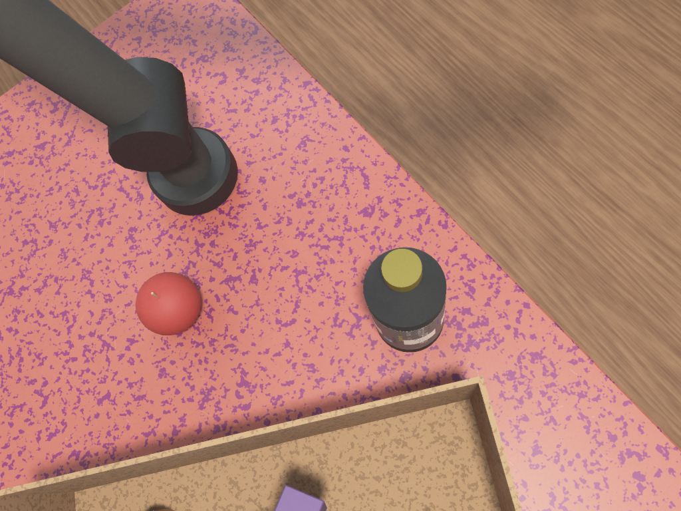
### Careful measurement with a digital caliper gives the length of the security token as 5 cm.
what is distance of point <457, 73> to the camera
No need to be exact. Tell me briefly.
The camera is 148 cm from point <457, 73>.

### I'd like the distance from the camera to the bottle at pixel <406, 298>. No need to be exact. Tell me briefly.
Looks like 48 cm.

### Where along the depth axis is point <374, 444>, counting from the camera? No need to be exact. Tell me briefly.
58 cm, roughly.

